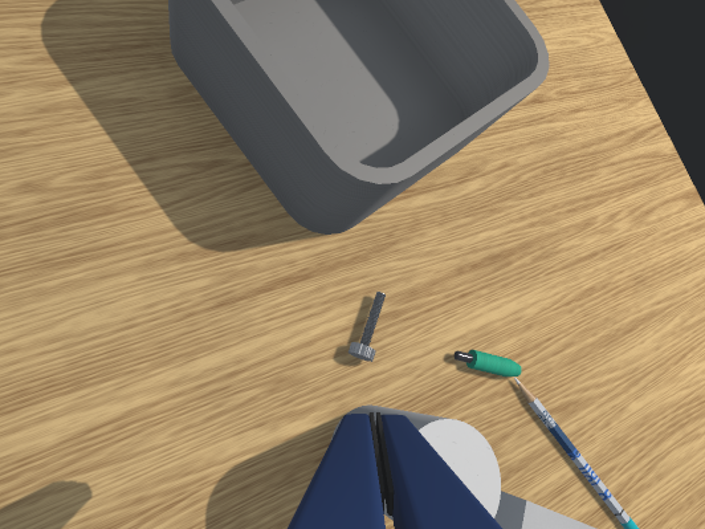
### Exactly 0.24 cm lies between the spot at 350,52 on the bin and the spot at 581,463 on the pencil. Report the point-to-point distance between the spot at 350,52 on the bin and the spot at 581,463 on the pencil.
0.24 cm can't be right. It looks like about 30.2 cm.

